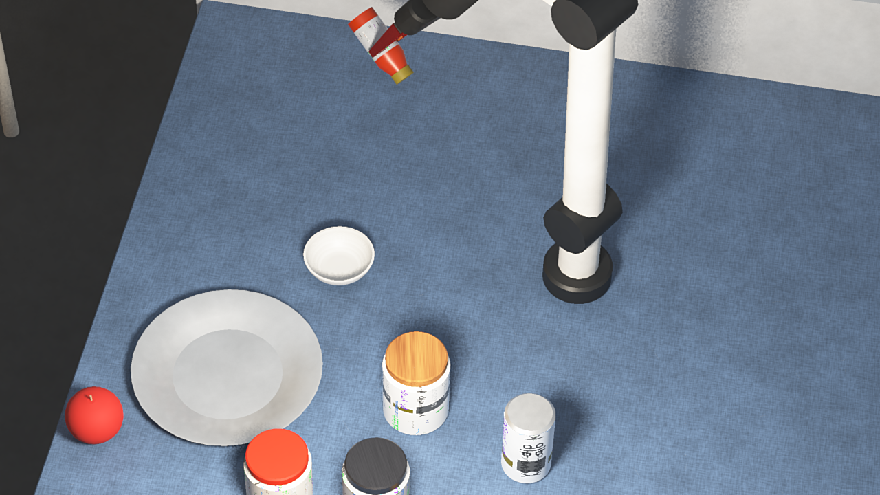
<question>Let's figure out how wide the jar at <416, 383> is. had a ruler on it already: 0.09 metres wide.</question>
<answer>0.09 metres</answer>
